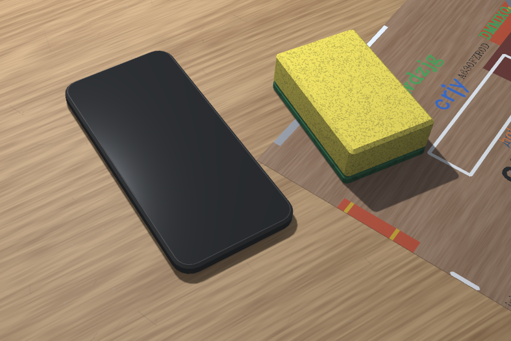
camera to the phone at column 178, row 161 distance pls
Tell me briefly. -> The camera is 47.3 centimeters from the phone at column 178, row 161.
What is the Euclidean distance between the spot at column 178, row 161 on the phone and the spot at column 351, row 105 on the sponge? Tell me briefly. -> Approximately 10.6 centimeters.
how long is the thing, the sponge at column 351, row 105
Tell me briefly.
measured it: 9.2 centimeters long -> It's 9.2 centimeters long.
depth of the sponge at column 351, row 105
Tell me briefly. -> The depth is 47.5 centimeters.
